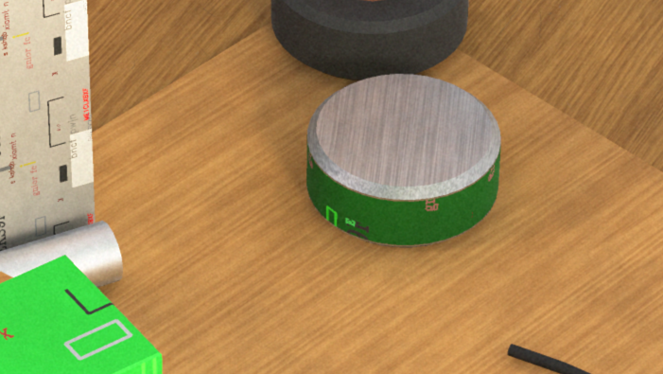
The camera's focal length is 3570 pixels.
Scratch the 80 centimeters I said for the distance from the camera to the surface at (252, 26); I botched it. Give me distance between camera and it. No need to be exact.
168 centimeters.
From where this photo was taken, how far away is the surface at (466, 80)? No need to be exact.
164 centimeters.
